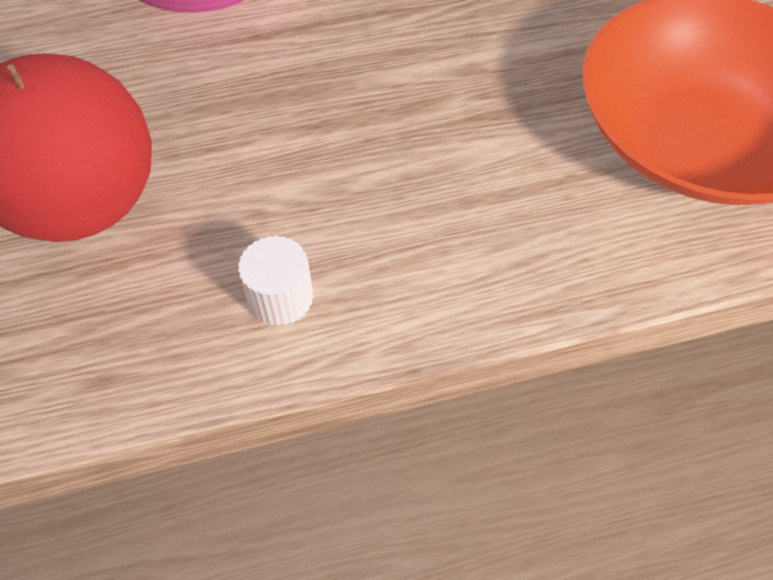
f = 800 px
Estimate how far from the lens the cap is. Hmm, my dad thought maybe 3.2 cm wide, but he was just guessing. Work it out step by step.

Real size ≈ 2.6 cm
Endpoints: (244, 286), (310, 275)
Apparent size = √((310 - 244)² + (286 - 275)²) = 67 px
Depth = focal length · real size / apparent size = 800 · 2.6 / 67 = 31.0 cm
